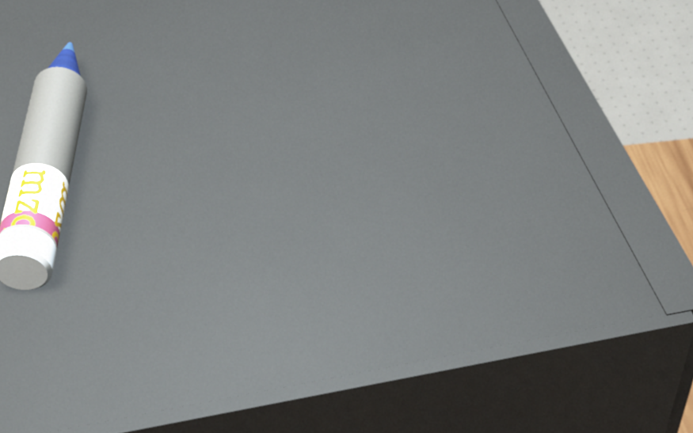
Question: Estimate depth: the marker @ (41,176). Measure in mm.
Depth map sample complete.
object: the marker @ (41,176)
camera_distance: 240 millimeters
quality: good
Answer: The answer is 240 millimeters.

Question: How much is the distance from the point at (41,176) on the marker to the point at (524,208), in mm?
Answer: It comes to 90 millimeters.

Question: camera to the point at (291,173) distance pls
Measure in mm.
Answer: 256 millimeters.

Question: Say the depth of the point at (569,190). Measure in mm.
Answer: It's 252 millimeters away.

